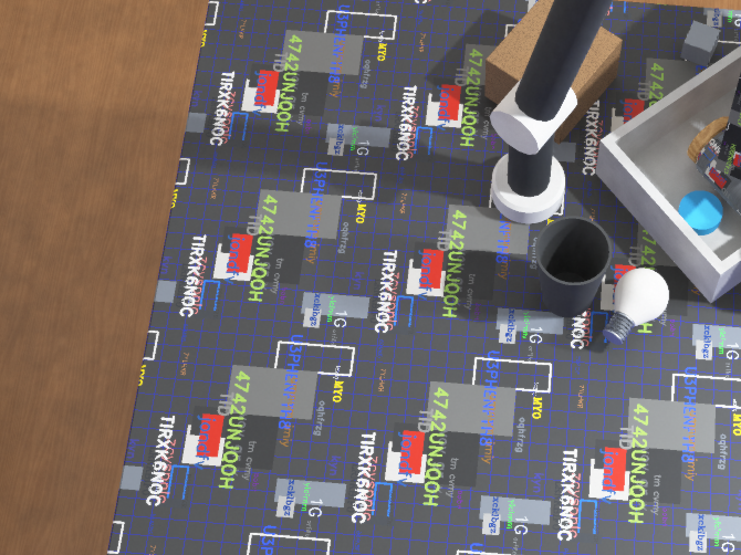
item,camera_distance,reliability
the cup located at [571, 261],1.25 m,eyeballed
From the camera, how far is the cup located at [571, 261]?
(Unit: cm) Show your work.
Real size ≈ 7.6 cm
Opposite edges: (538, 266), (607, 266)
Apparent size = 607 − 538 = 69 px
Focal length ≈ 1640 px
Depth = focal length × real size / apparent size = 1640 × 7.6 / 69 = 180.6 cm
